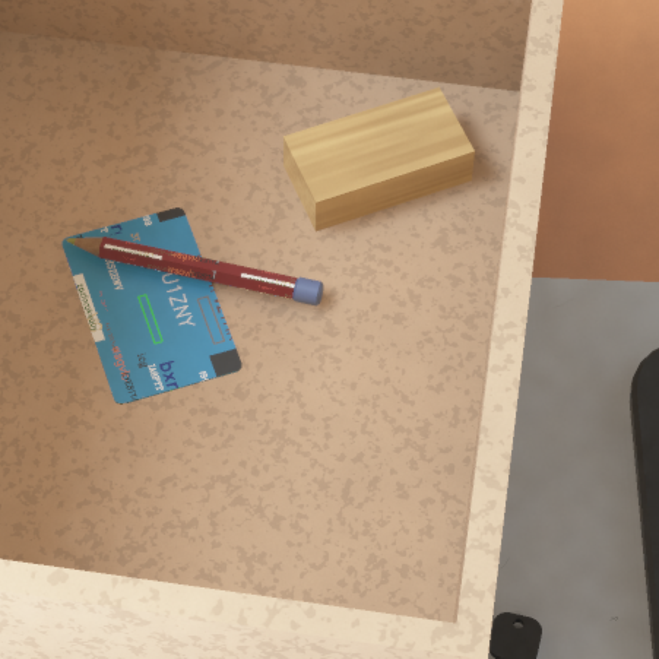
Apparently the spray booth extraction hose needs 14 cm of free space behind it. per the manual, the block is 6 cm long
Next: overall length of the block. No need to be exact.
6 cm end to end.
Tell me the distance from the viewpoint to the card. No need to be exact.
73 cm from the camera.
